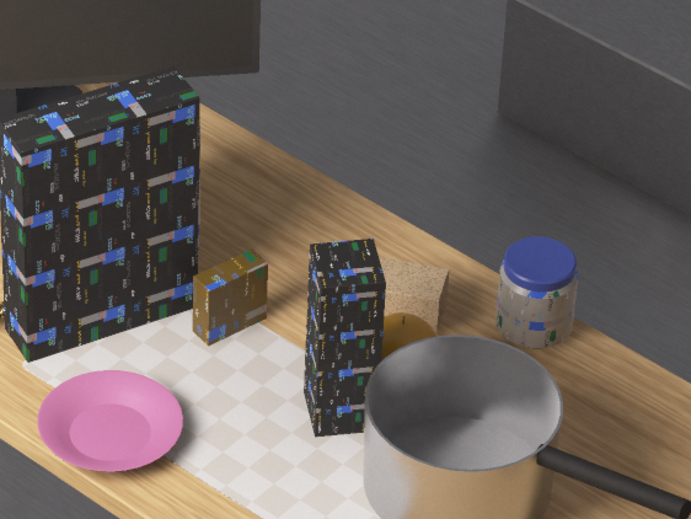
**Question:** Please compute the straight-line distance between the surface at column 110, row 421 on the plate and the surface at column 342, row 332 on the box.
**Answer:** A string stretched from the surface at column 110, row 421 on the plate to the surface at column 342, row 332 on the box would measure 0.28 meters.

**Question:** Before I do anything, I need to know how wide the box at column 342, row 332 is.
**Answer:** Measured across, the box at column 342, row 332 comes to 0.08 meters.

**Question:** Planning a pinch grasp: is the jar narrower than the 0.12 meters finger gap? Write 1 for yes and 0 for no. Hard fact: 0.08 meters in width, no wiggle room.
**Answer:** 1

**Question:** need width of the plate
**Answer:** The width of the plate is 0.15 meters.

